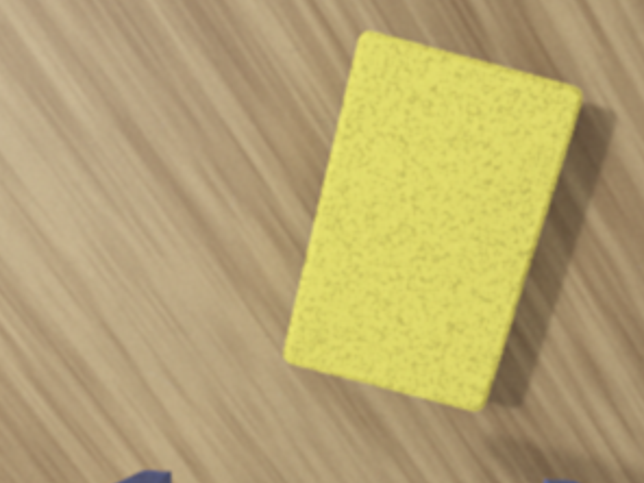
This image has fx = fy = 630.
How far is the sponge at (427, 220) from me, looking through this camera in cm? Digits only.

20.9

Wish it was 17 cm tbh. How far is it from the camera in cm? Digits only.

20.9

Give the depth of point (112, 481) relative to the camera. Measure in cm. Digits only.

25.9

